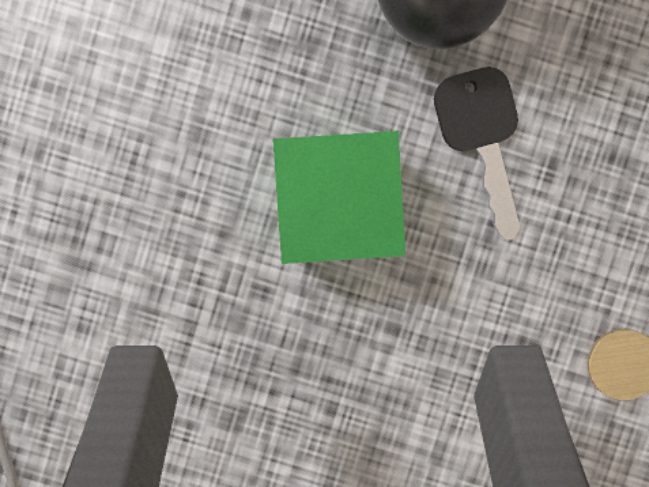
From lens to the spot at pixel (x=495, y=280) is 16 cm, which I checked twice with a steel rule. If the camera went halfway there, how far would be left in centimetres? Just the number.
8
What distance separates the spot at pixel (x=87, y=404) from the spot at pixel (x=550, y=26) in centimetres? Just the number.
17
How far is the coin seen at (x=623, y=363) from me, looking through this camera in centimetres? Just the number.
16
